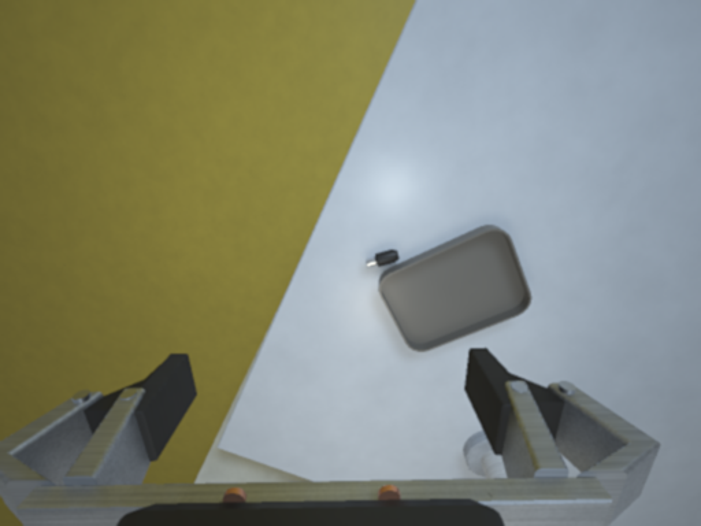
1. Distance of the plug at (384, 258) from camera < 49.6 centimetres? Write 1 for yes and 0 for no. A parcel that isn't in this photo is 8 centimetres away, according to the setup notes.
1.
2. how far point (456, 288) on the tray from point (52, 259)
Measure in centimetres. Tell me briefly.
approx 169.6 centimetres
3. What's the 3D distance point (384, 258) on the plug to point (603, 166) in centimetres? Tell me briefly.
Approximately 27.2 centimetres.
